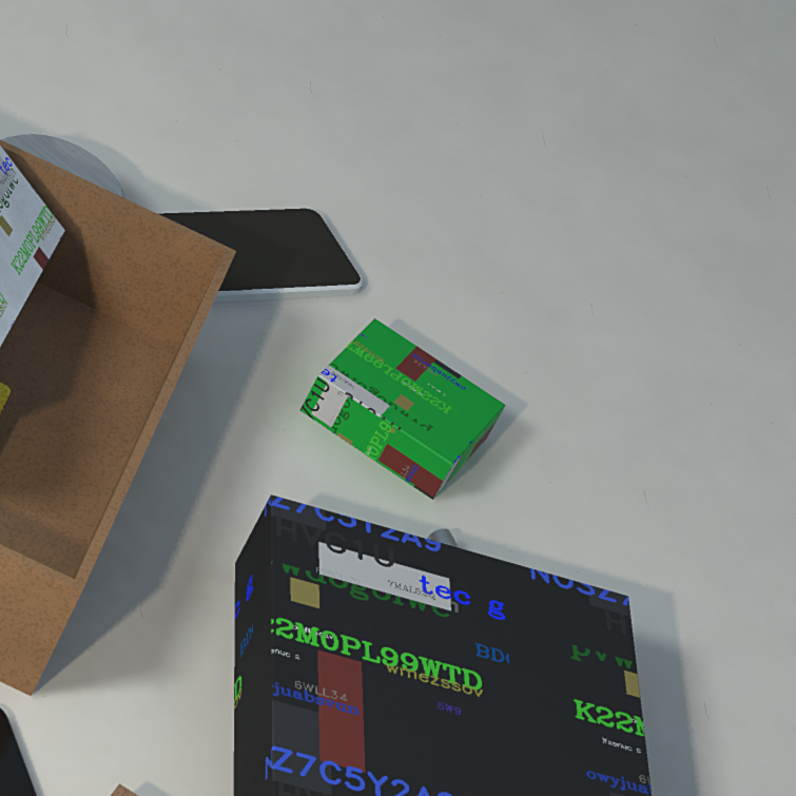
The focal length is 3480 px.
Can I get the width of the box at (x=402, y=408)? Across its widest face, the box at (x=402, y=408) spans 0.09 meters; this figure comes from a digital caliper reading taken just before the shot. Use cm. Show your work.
True size = 9.0 cm (given)
There's nothing to calculate: the width is 9.0 cm.
